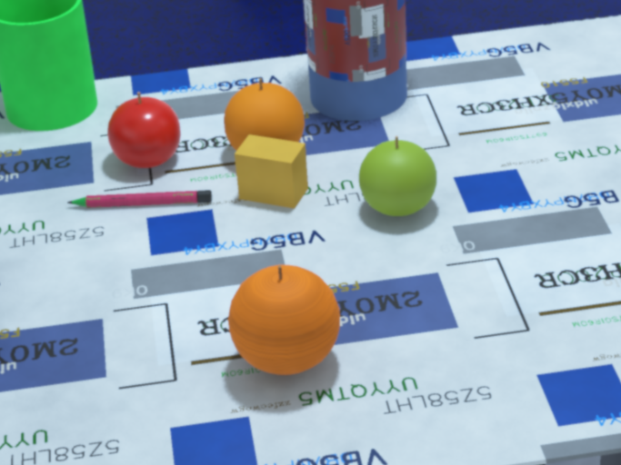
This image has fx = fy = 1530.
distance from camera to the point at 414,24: 304 centimeters.
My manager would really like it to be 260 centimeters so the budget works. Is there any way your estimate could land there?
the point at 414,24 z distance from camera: 304 centimeters.
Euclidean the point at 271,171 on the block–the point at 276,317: 23 centimeters.
